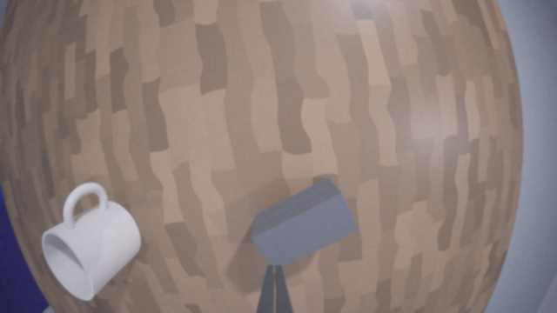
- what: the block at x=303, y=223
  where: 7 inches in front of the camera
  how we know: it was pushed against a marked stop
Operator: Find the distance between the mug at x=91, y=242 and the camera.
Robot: 6 inches.
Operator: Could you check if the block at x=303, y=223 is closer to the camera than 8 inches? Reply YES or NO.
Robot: YES.
